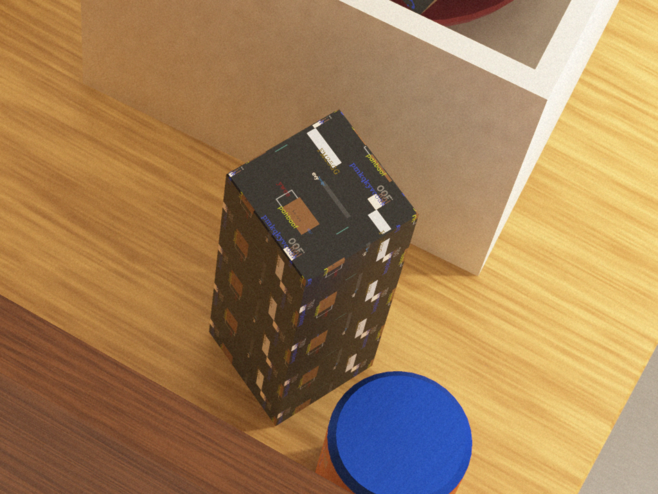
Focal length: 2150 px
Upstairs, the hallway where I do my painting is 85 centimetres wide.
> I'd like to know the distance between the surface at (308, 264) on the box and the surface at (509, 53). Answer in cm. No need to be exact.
34 centimetres.
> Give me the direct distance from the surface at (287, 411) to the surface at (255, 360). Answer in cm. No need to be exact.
4 centimetres.
